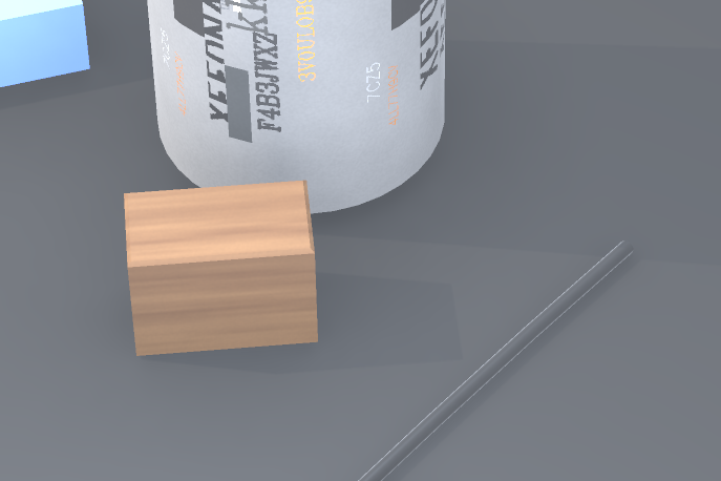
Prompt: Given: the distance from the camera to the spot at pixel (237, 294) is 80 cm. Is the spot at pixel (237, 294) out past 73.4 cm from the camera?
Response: yes

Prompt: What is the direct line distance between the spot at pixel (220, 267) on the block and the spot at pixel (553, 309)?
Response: 9.6 cm

